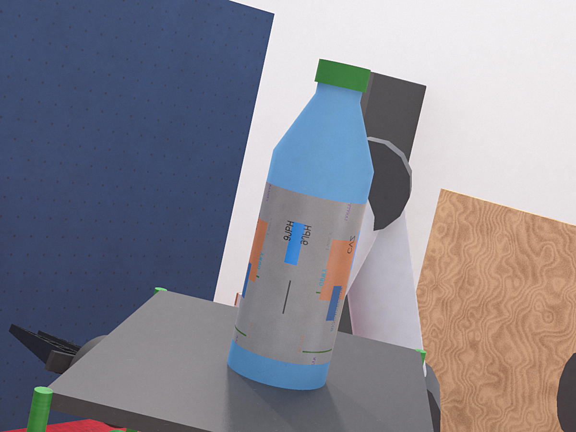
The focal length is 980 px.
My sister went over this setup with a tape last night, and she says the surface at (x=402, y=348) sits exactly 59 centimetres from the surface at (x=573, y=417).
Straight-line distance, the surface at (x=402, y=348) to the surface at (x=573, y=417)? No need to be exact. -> 59 centimetres
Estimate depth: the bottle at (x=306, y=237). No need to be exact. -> 70 centimetres
